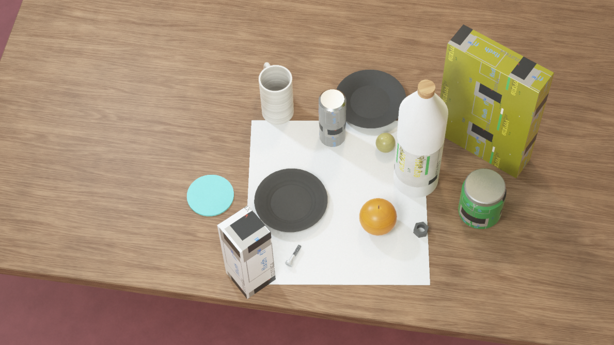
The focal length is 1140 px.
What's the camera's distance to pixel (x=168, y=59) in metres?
Around 2.39 metres

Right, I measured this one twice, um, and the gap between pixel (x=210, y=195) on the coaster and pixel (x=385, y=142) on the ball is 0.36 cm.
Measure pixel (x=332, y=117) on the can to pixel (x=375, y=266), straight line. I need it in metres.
Around 0.3 metres

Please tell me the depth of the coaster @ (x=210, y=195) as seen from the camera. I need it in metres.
Around 2.21 metres

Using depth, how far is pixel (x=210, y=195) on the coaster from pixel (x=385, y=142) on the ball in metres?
It looks closer to 0.36 metres, so I'd double-check that 0.36 cm.

